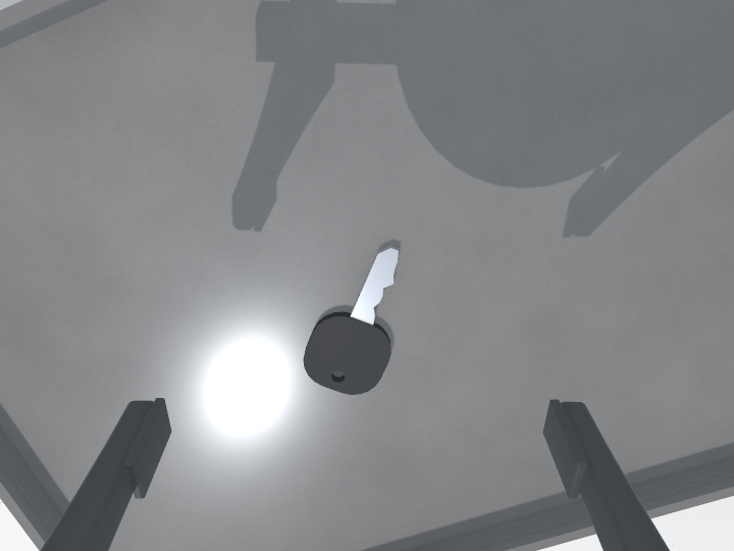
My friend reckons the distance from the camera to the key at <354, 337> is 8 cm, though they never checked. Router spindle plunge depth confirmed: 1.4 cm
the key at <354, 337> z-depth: 16 cm
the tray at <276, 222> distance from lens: 15 cm
